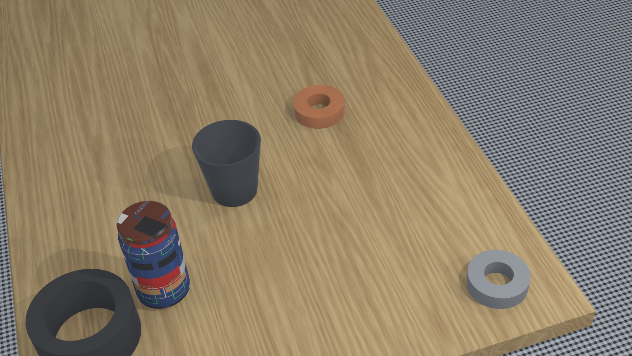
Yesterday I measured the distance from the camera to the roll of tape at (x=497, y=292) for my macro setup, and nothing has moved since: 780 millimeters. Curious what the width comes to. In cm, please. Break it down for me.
Distance = 78.0 cm (your figure)
Endpoints: (467, 273), (529, 284)
Apparent size = sqrt((529 - 467)^2 + (284 - 273)^2) = 63 px
Focal length: about 840 px
Physical size = distance * apparent size / focal length = 78.0 * 63 / 840 = 5.8 cm
